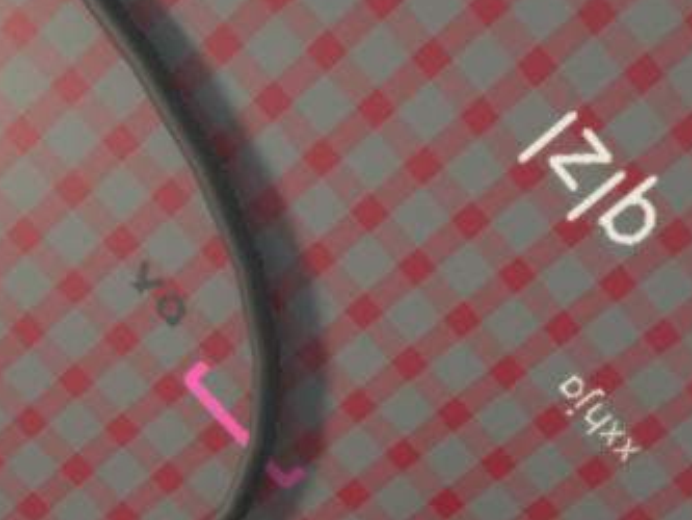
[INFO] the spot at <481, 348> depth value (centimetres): 11.3
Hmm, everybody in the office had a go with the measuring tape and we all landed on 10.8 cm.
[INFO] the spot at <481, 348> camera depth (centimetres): 10.8
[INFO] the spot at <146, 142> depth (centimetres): 11.3
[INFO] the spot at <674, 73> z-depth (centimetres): 9.7
